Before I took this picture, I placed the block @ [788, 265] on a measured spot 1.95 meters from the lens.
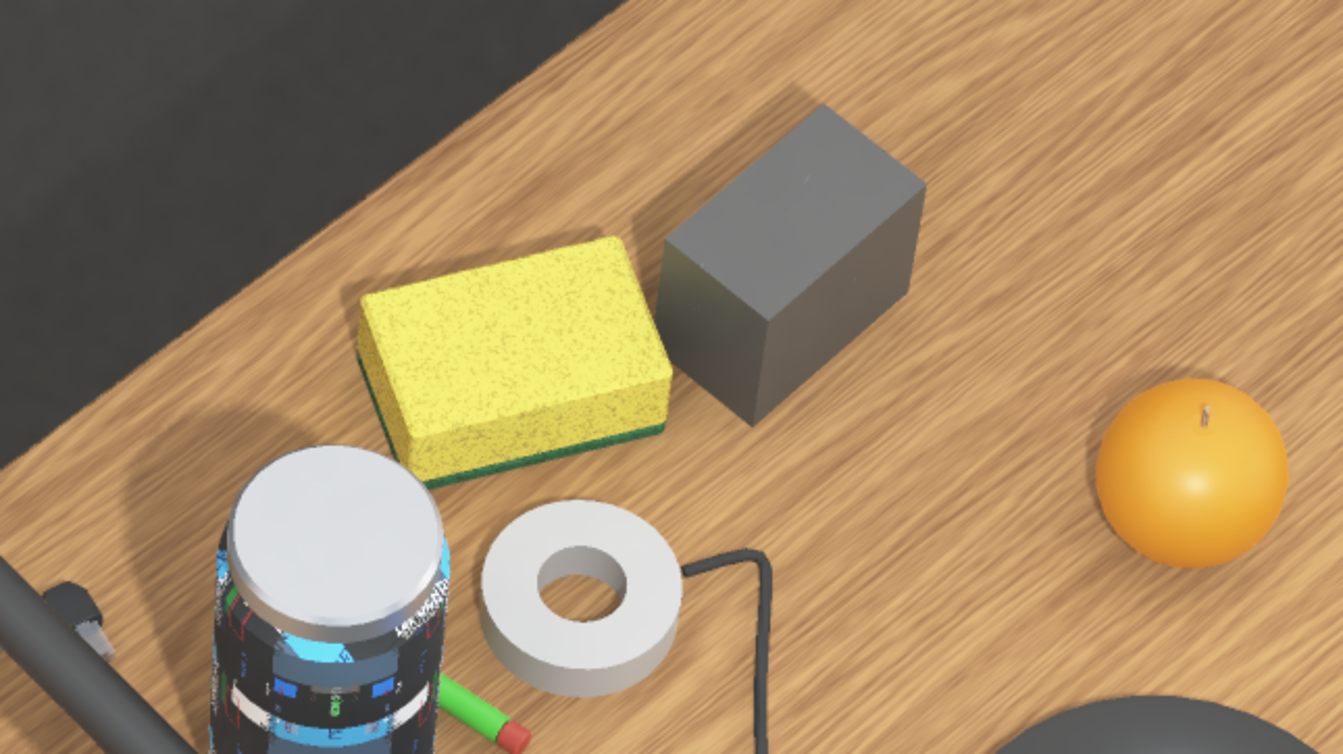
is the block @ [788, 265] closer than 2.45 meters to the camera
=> Yes
